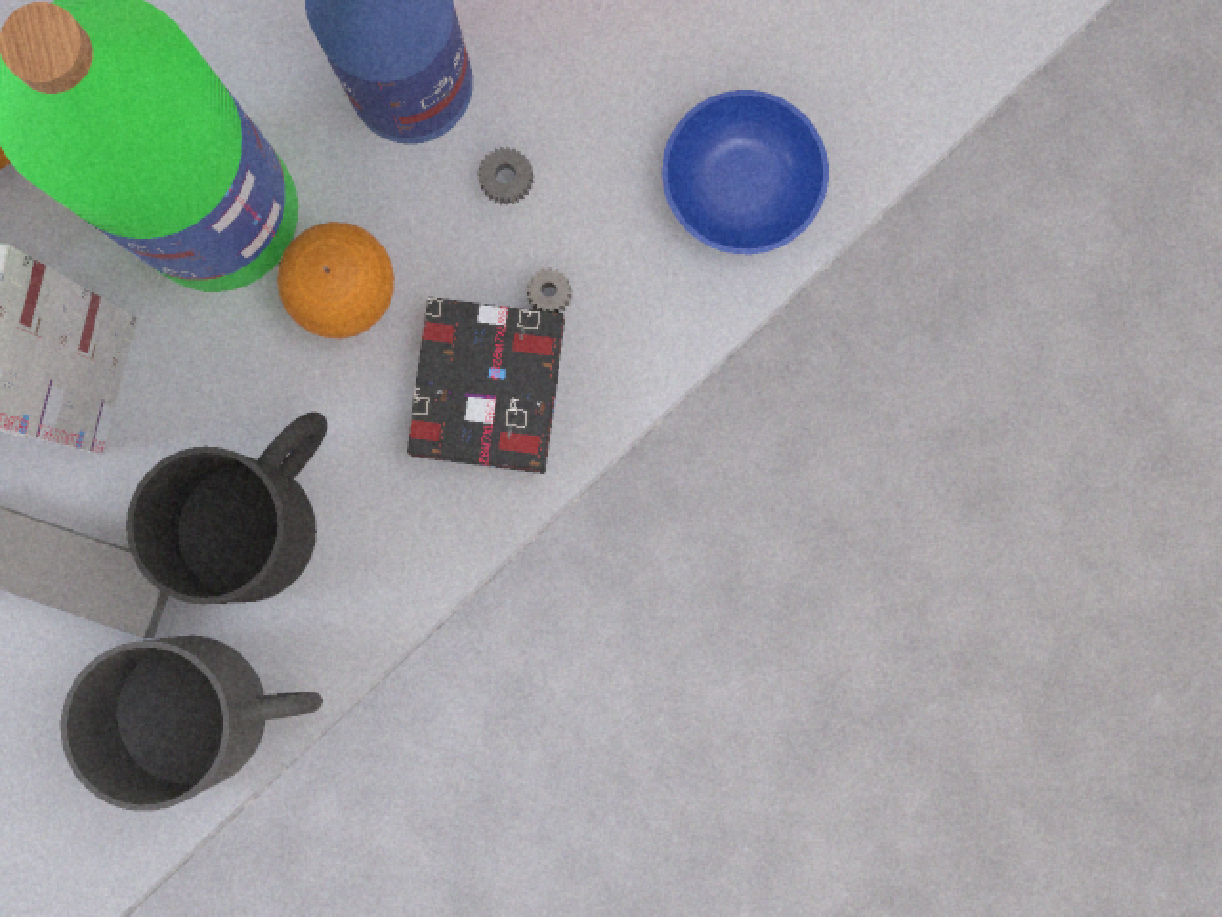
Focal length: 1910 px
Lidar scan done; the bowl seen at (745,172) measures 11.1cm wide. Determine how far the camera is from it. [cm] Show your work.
Physical size: about 11.1 cm (from the question)
Edge pixels: (663, 171), (827, 171)
Size in the image = 827 - 663 = 164 px
Depth = focal length * physical size / size in the image = 1910 * 11.1 / 164 = 129.3 cm
